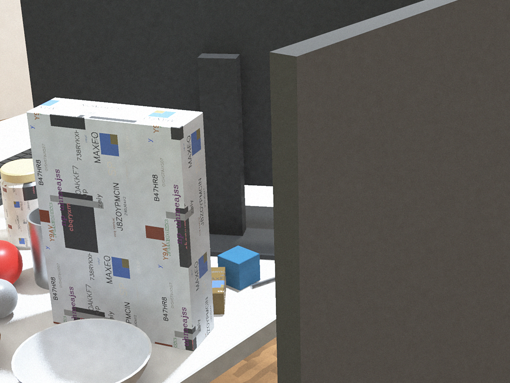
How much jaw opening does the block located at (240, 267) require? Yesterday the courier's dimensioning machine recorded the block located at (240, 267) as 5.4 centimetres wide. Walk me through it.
Physical size = 5.4 cm (from the question)
There's nothing to calculate: the width is 5.4 cm.
